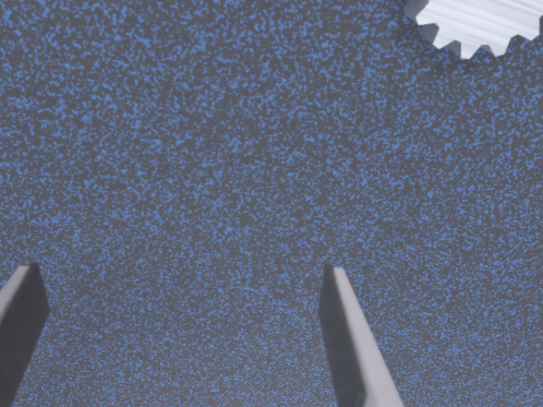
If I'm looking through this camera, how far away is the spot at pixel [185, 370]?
Measured from the camera, the spot at pixel [185, 370] is 299 millimetres away.
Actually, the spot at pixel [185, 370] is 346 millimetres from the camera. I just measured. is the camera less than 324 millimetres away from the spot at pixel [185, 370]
no
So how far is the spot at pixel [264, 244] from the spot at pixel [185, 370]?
The vector from the spot at pixel [264, 244] to the spot at pixel [185, 370] has a length of 129 millimetres.
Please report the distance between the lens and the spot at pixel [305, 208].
In camera coordinates, the spot at pixel [305, 208] has a depth of 269 millimetres.
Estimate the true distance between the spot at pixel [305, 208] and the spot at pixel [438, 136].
Taking depth into account, the spot at pixel [305, 208] and the spot at pixel [438, 136] are 79 millimetres apart.
